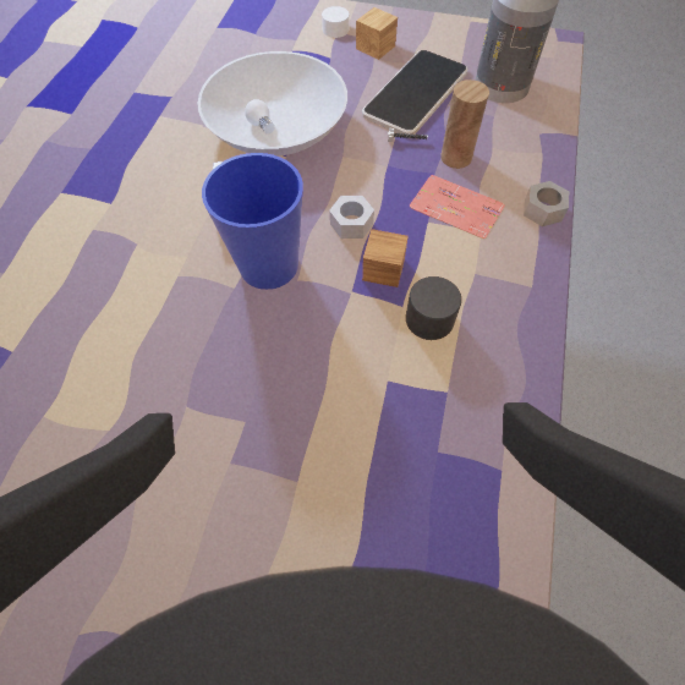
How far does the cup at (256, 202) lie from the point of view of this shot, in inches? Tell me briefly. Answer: Close to 19 inches.
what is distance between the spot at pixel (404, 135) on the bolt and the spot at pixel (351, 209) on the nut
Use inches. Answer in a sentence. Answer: The distance is about 5 inches.
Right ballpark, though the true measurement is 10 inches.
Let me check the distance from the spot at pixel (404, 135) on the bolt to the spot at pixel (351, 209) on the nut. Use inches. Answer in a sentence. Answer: I get 10 inches.
